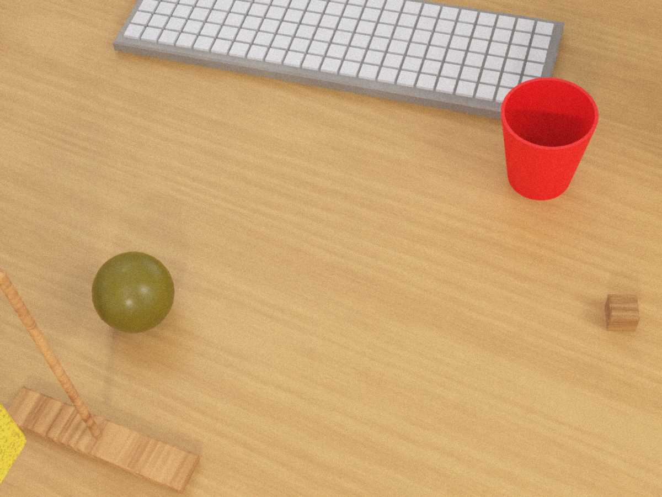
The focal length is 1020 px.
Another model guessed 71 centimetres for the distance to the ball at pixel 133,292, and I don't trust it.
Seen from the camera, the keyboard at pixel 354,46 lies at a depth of 99.9 centimetres.
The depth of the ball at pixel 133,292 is 79.9 centimetres.
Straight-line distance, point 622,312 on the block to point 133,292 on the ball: 38.6 centimetres.
